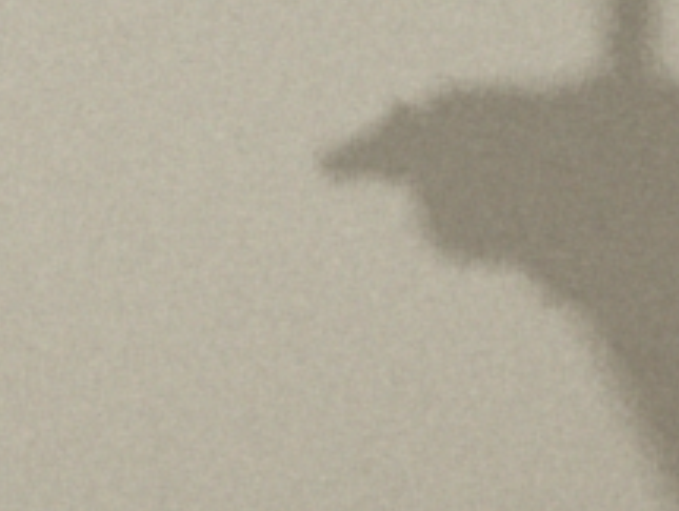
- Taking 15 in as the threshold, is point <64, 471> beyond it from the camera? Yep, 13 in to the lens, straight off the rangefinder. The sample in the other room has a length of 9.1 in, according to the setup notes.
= No.
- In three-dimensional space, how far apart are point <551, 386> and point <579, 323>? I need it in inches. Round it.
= 1
